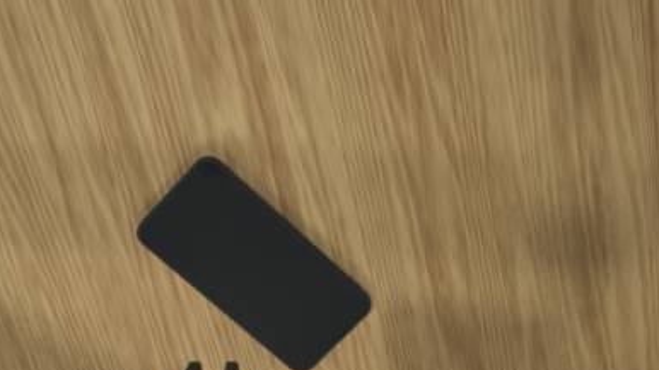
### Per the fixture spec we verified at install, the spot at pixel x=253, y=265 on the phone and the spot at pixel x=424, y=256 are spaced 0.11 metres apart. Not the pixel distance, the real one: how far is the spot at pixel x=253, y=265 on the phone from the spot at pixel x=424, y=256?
0.11 metres

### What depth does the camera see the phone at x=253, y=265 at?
0.324 metres

